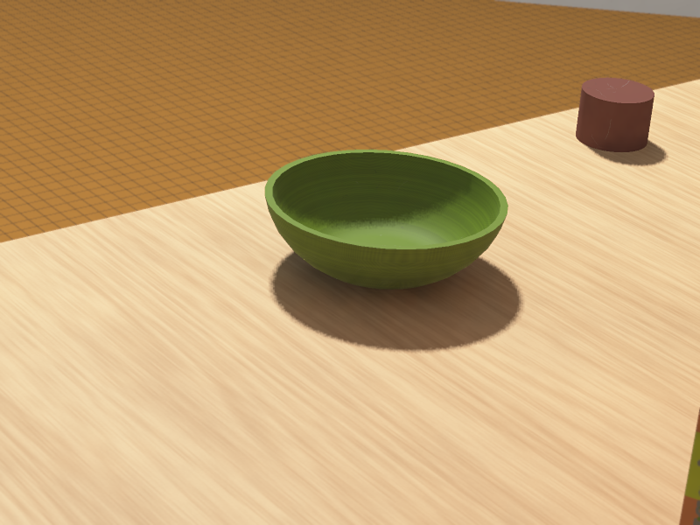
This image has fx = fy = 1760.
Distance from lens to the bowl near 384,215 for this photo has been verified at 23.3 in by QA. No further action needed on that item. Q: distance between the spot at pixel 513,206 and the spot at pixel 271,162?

From the spot at pixel 513,206 to the spot at pixel 271,162 it is 65.7 in.

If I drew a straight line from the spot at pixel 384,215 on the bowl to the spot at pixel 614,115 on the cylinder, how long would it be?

Taking depth into account, the spot at pixel 384,215 on the bowl and the spot at pixel 614,115 on the cylinder are 4.9 in apart.

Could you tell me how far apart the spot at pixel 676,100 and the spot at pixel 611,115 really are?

The vector from the spot at pixel 676,100 to the spot at pixel 611,115 has a length of 2.9 in.

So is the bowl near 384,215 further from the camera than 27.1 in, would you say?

No.

